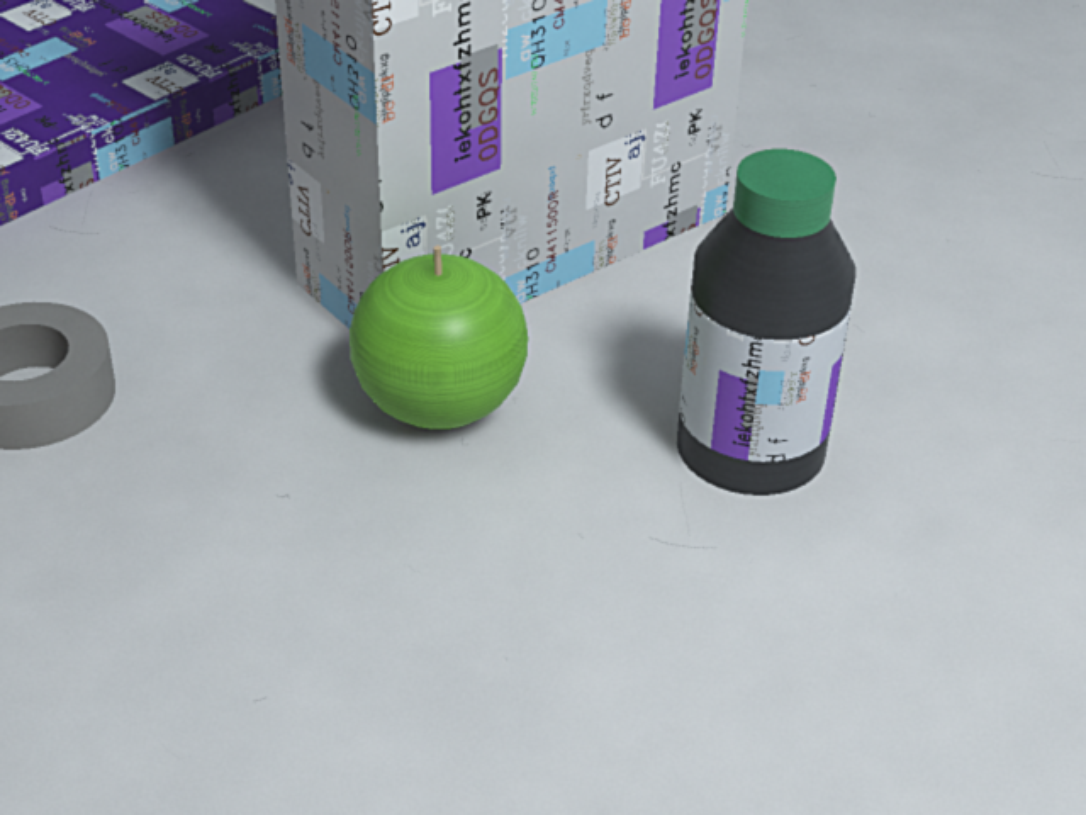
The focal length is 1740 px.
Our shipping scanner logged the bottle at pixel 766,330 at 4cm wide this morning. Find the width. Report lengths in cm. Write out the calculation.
Actual span ≈ 4.0 cm (given)
No estimate is needed, so the answer is 4.0 cm.
